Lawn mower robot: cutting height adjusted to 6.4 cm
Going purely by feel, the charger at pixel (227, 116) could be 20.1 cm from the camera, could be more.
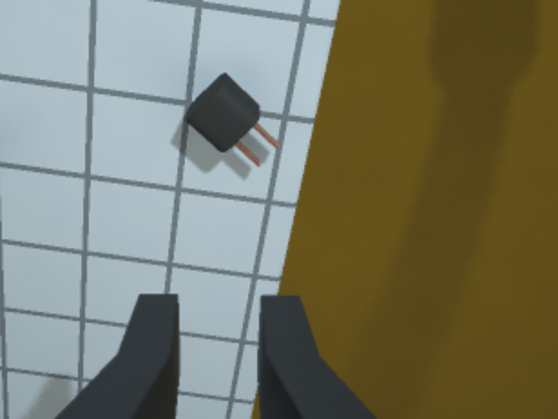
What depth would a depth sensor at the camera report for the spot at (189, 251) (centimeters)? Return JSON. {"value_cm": 32}
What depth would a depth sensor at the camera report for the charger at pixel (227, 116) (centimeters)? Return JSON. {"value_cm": 25.6}
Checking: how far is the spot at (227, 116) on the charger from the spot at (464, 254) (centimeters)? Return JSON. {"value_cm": 112.8}
